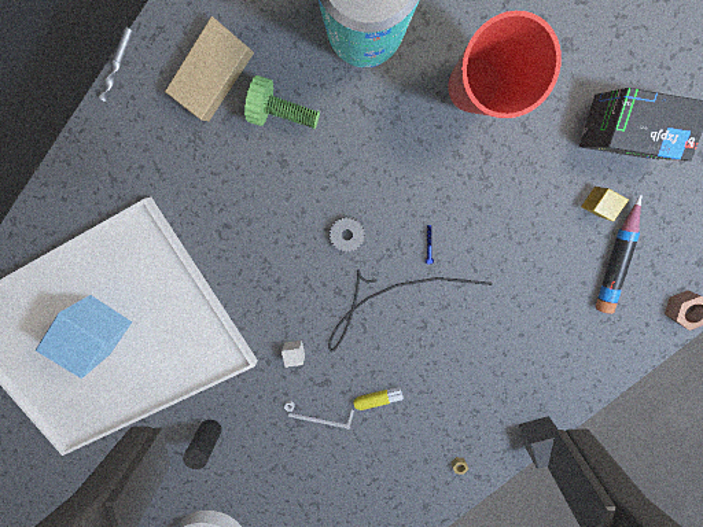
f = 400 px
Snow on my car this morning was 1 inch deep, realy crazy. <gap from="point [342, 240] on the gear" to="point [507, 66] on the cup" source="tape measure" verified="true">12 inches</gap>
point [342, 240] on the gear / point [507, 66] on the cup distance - 12 inches
